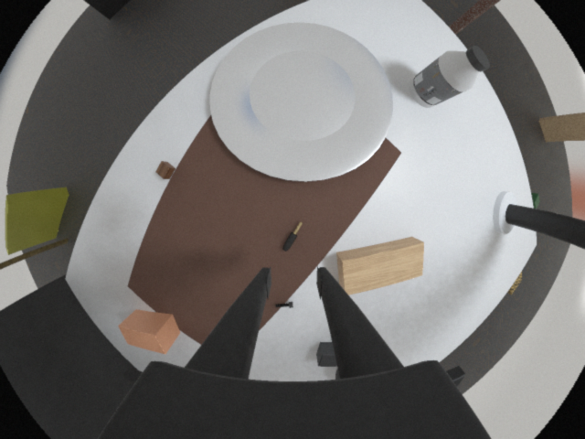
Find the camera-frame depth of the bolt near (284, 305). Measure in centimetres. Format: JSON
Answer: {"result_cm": 28.1}
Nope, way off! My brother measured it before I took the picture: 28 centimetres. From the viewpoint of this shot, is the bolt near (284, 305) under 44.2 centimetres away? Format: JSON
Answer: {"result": true}
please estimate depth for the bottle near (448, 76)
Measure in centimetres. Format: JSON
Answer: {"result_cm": 14.6}
